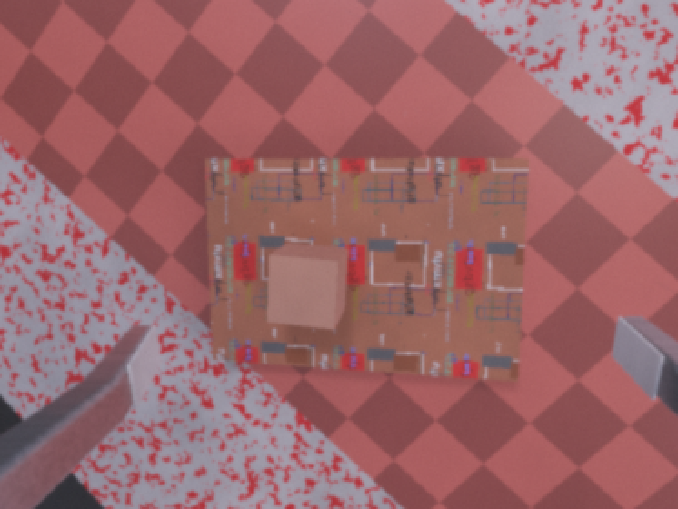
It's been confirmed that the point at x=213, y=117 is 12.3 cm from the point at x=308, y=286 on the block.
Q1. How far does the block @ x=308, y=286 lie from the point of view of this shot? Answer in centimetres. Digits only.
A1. 26.2

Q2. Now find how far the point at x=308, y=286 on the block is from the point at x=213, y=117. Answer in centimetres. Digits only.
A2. 12.3

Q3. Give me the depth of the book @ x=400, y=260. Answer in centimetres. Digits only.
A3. 28.8

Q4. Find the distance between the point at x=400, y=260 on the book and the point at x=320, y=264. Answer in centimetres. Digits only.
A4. 5.2

